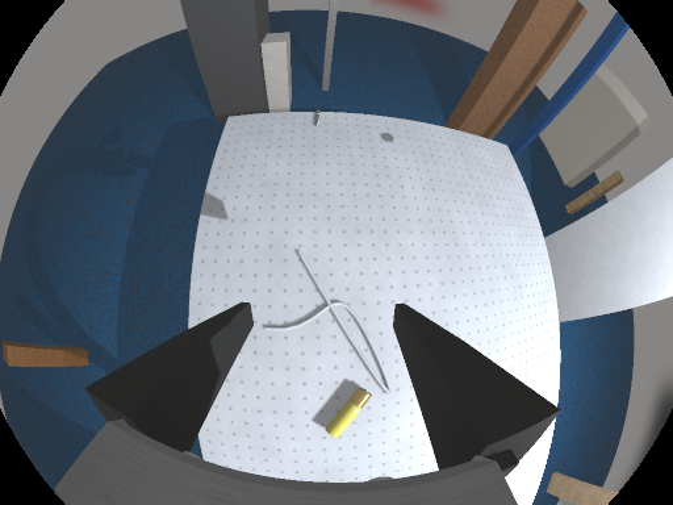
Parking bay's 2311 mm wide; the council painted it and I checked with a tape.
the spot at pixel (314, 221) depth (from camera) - 290 mm
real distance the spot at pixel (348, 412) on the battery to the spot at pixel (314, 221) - 231 mm
